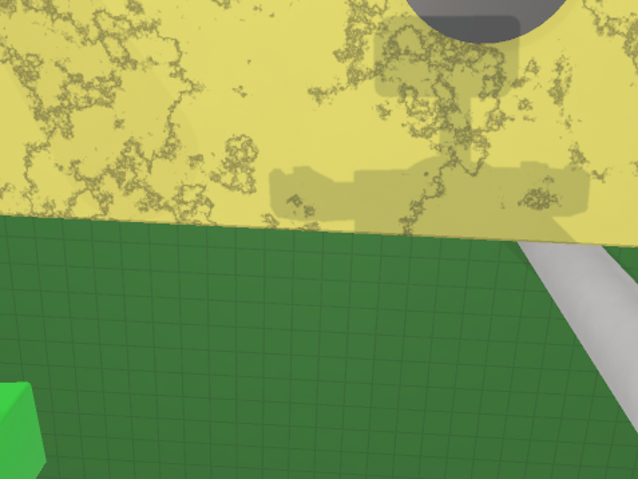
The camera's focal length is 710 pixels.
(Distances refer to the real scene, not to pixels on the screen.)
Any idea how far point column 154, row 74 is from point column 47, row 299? It comes to 120.3cm.
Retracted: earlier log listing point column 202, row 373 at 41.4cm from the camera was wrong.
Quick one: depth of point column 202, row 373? Depth: 151.9cm.
